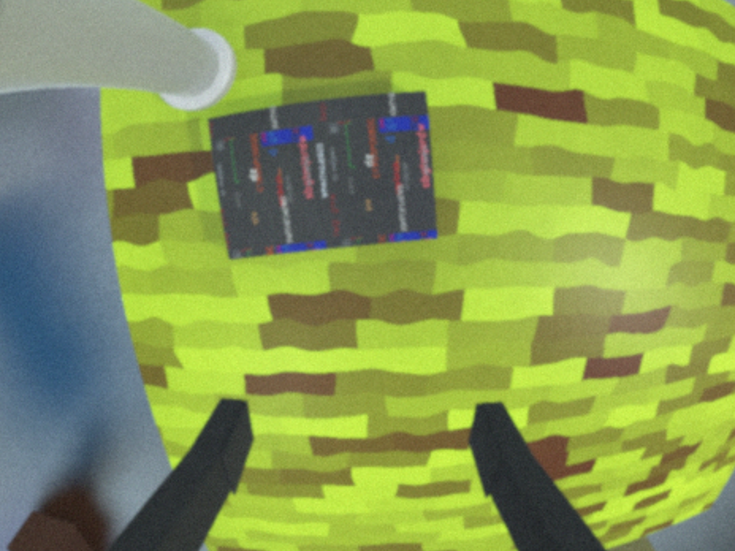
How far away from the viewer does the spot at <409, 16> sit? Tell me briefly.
Around 35.2 cm.

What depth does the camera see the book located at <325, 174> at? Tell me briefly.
37 cm, roughly.

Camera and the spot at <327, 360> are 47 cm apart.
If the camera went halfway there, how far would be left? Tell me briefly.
That would be 23.5 cm.

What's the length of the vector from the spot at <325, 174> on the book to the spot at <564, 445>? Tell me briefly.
It comes to 52.5 cm.

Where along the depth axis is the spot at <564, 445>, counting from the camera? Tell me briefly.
That's 53 cm.

